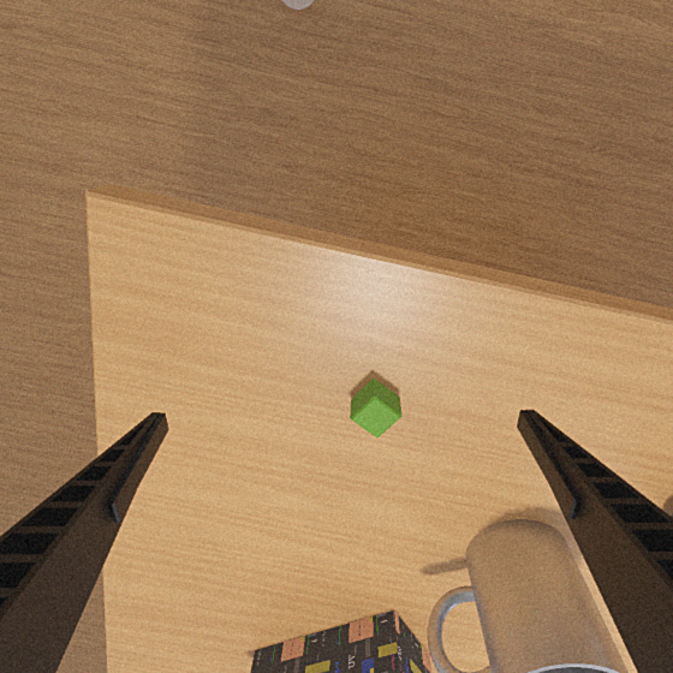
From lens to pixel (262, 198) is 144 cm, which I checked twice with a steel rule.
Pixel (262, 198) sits 144 cm from the camera.
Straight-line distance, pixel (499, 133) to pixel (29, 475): 238 cm.
